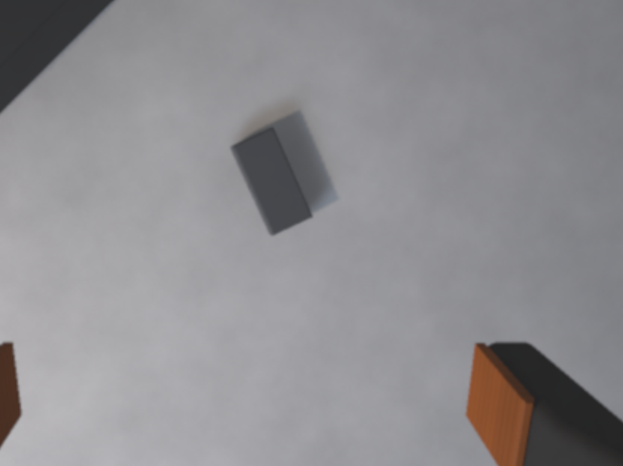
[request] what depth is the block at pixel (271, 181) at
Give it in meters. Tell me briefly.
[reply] Approximately 0.35 m.
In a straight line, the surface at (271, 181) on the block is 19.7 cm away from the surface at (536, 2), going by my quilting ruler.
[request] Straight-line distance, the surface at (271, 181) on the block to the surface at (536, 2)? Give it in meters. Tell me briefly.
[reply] The answer is 0.197 m.
